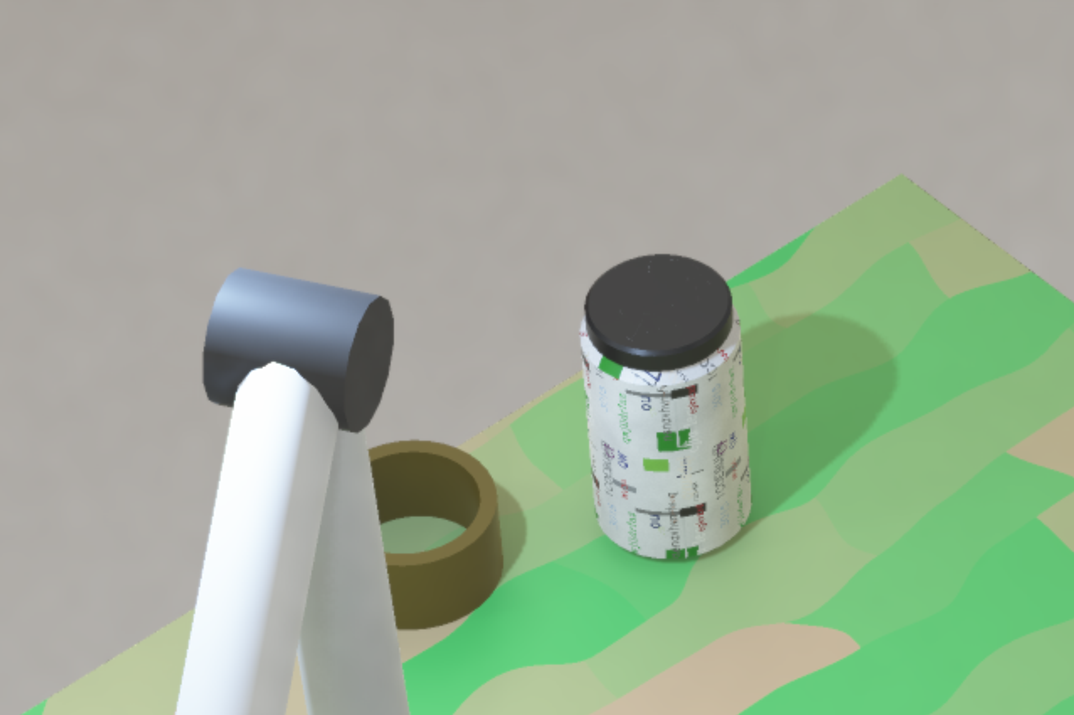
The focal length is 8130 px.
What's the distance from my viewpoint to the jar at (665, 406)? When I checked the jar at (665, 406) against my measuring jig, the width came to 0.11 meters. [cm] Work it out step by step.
Physical size ≈ 11.0 cm (from the question)
Edges: (587, 411), (745, 401)
Apparent size = √((745 − 587)² + (411 − 401)²) = 158 px
Distance from the camera = focal length × physical size / apparent size = 8130 × 11.0 / 158 = 566.0 cm
